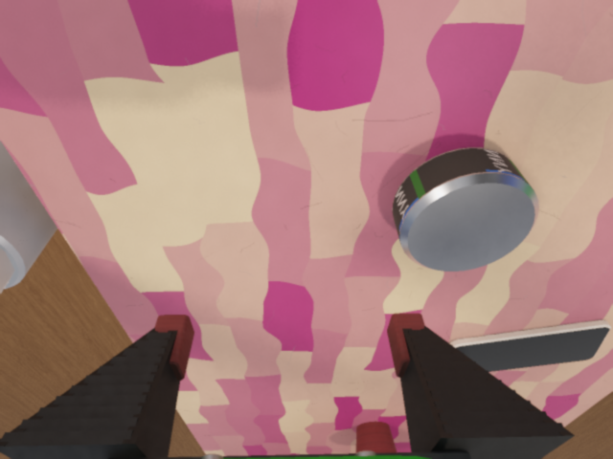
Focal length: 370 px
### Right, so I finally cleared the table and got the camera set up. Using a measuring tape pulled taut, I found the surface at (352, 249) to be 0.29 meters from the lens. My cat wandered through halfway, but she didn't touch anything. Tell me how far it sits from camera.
0.29 meters.

